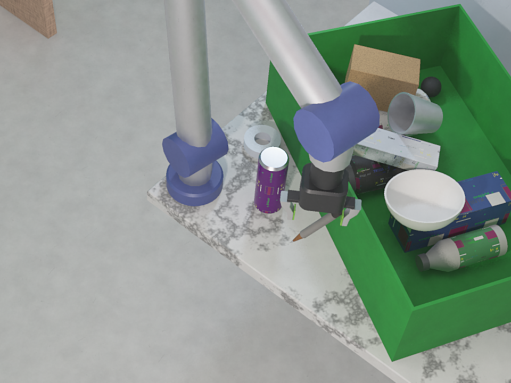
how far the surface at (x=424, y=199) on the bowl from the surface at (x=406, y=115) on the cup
About 0.16 metres, straight-line.
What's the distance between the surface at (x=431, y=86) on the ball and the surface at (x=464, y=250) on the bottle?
They're about 0.41 metres apart.
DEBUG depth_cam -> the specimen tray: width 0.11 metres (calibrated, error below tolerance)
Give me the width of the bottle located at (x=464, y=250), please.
That'd be about 0.06 metres.
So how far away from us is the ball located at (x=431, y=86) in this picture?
Roughly 1.85 metres from the viewpoint.
